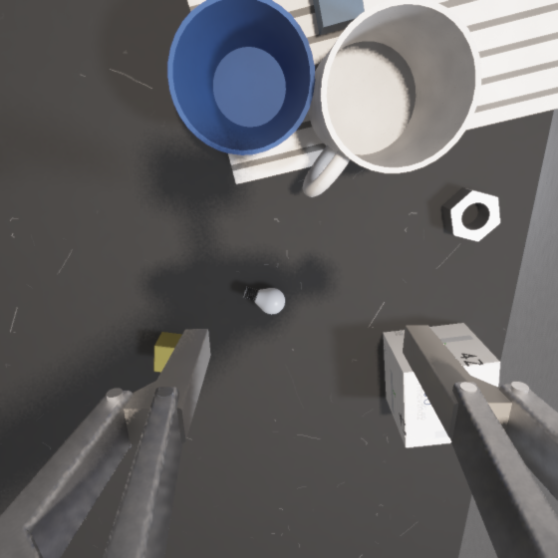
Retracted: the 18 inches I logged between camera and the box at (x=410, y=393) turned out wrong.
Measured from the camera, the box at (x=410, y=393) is 13.6 inches away.
